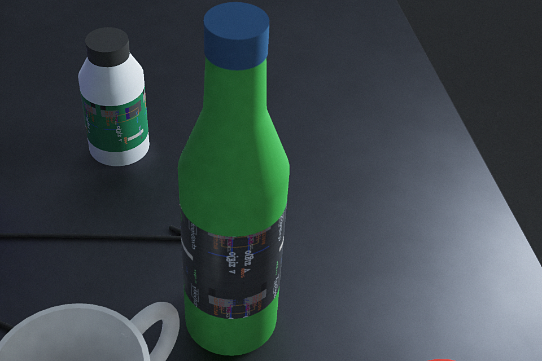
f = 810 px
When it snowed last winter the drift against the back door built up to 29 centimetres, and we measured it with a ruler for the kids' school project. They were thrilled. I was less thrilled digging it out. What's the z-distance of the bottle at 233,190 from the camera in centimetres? roughly 40.9 centimetres
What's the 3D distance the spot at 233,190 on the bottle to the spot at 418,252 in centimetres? roughly 21.5 centimetres
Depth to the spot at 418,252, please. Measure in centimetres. roughly 57.8 centimetres
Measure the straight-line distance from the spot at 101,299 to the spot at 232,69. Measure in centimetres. roughly 23.2 centimetres
